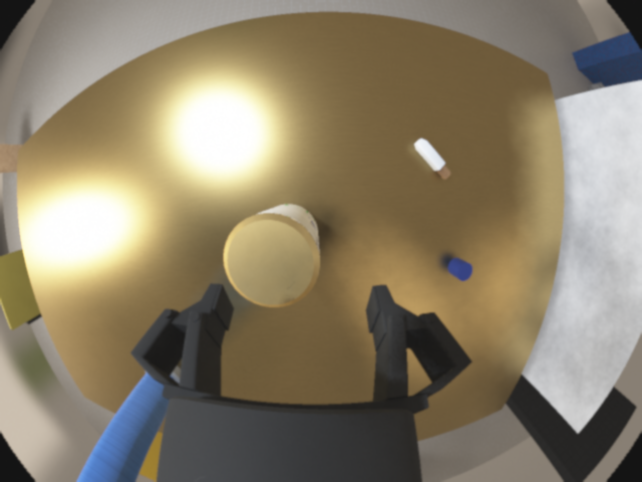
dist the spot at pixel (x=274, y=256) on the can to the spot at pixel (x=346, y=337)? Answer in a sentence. Measured point to point, the spot at pixel (x=274, y=256) on the can and the spot at pixel (x=346, y=337) are 20.5 cm apart.
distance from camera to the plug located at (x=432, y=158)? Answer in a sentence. The plug located at (x=432, y=158) is at a depth of 23.8 cm.
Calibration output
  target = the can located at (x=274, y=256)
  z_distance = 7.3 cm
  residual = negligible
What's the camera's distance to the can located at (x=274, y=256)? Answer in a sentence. The camera sees the can located at (x=274, y=256) at a depth of 7.3 cm.
